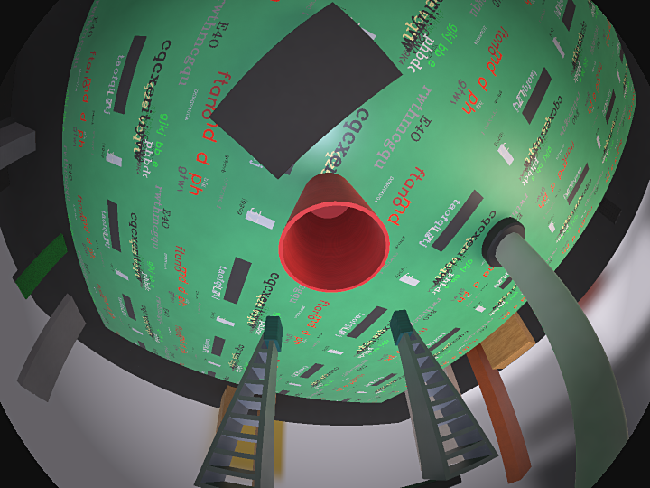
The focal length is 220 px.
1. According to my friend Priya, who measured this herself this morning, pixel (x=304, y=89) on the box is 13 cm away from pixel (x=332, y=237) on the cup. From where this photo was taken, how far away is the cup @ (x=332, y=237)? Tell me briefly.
The camera is 20.6 cm from the cup @ (x=332, y=237).
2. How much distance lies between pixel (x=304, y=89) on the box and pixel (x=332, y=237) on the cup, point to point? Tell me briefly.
13 cm, as you mentioned.
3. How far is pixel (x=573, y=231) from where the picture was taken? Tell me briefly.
25.7 cm.
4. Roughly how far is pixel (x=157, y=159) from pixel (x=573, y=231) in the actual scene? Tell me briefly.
I get 70 cm.
